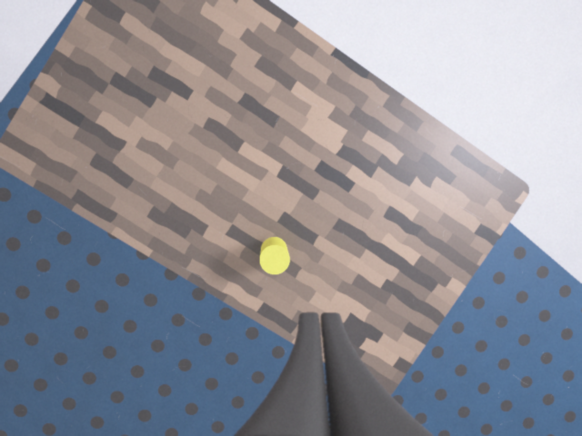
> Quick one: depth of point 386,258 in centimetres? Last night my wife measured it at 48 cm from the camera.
48 cm
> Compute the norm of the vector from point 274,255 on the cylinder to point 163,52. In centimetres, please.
27.7 cm
